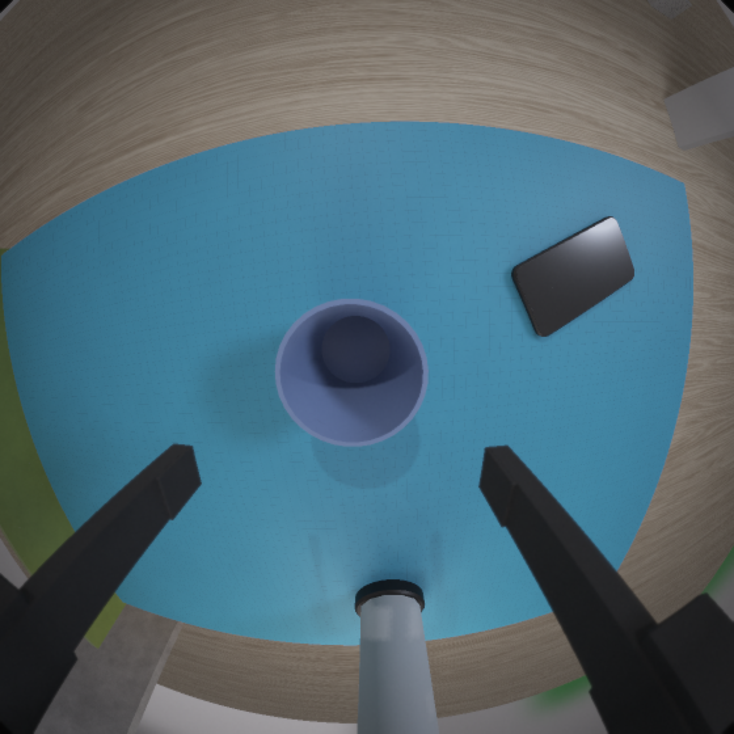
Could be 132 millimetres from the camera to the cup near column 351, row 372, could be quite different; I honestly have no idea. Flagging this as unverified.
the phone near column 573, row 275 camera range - 234 millimetres.
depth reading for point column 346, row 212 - 232 millimetres.
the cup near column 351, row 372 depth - 259 millimetres.
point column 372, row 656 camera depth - 230 millimetres.
